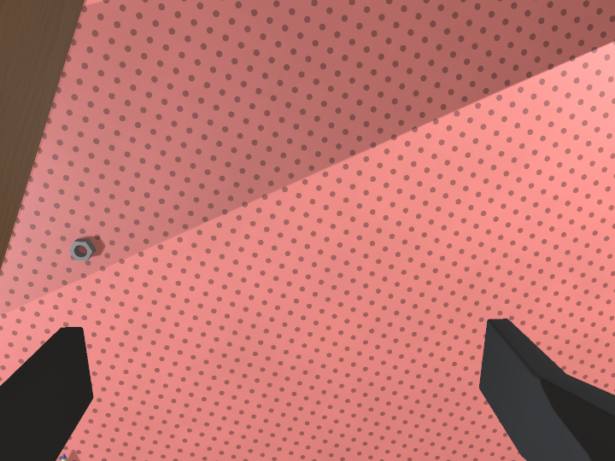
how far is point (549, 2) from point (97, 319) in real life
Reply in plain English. Just about 35.4 cm.
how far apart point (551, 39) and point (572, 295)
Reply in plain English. I get 17.7 cm.
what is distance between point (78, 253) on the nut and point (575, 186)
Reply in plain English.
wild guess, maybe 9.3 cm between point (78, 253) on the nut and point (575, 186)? roughly 33.2 cm
